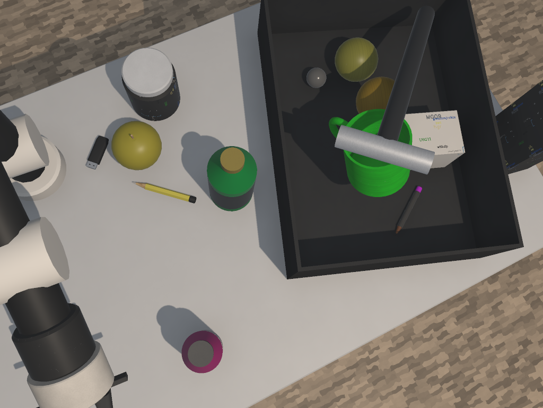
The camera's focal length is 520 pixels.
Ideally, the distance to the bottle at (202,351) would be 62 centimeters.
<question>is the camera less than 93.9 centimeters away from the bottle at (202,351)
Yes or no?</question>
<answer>yes</answer>
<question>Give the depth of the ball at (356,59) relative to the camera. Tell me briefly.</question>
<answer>About 78.6 centimeters.</answer>
